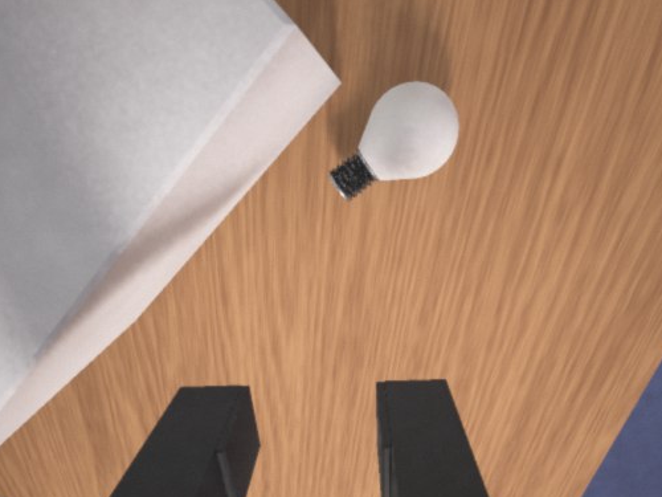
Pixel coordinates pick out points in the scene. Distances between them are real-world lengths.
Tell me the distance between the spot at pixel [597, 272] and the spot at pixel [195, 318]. 16.3 cm.
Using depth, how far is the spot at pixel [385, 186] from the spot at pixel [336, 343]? 7 cm.
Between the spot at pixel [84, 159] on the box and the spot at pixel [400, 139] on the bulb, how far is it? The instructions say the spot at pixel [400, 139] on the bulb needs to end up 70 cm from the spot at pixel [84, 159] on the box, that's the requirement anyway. 7.2 cm.
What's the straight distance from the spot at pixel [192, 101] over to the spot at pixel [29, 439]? 23.3 cm.
